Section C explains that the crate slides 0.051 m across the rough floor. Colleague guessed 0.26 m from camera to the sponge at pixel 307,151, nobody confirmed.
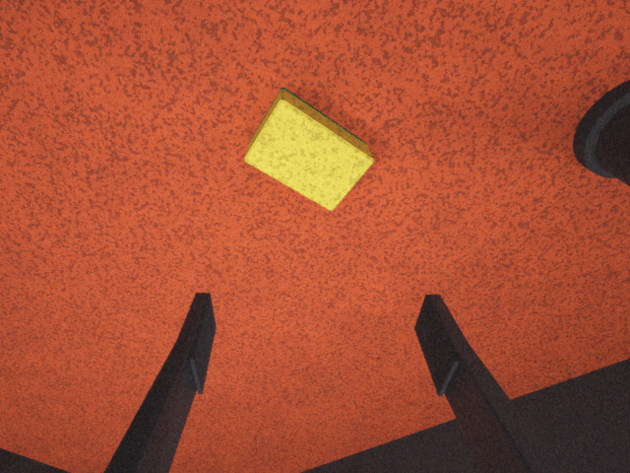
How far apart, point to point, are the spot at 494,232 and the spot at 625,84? about 0.168 m
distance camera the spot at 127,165 about 0.346 m
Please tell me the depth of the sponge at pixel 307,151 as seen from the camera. about 0.306 m
